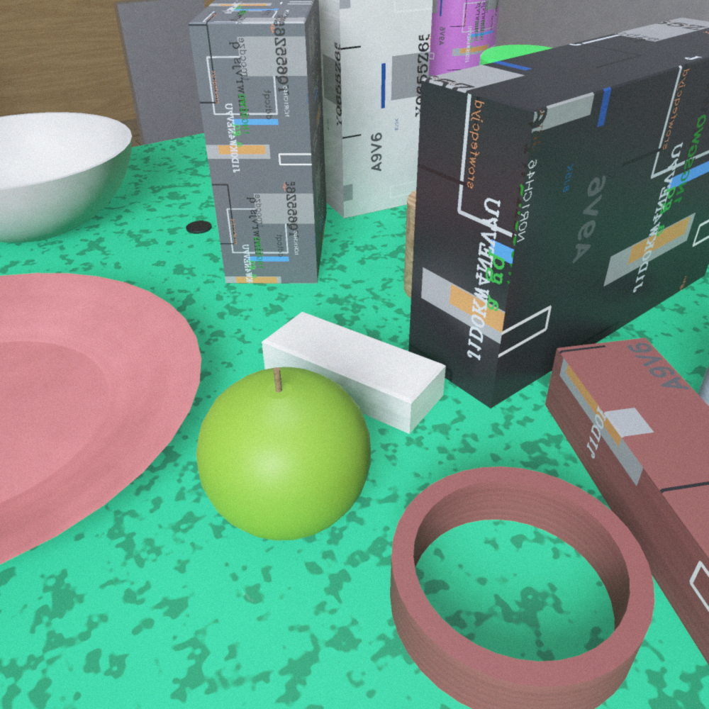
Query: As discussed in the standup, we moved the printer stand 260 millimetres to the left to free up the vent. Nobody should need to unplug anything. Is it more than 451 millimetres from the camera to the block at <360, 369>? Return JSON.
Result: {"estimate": false}
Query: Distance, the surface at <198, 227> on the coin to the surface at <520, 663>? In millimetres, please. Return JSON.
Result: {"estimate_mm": 400}
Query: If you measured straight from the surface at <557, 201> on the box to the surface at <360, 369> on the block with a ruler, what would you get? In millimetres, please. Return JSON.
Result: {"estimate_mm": 121}
